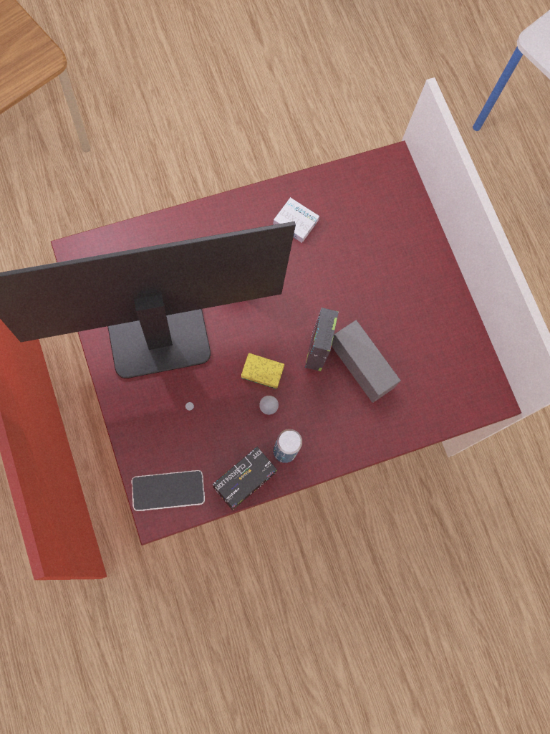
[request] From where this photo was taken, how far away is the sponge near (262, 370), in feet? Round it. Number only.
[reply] 6
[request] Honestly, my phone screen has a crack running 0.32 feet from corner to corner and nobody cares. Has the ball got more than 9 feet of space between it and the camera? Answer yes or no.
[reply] No
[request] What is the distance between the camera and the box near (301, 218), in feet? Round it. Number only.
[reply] 6
